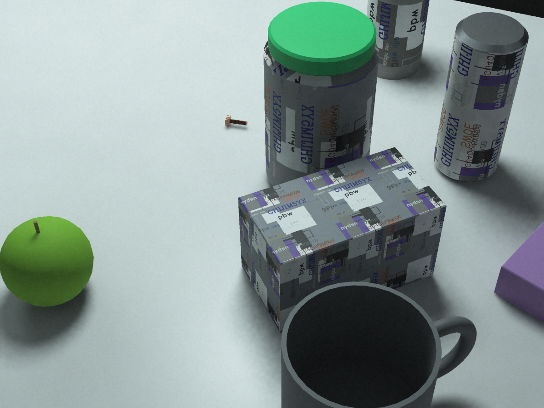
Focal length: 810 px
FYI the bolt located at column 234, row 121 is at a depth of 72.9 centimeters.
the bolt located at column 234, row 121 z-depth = 72.9 centimeters
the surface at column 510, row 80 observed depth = 60.6 centimeters
